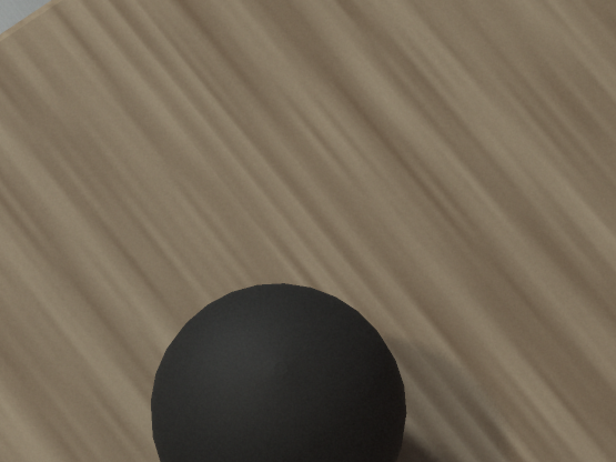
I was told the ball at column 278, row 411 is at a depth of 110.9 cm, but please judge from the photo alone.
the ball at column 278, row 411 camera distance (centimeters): 62.5
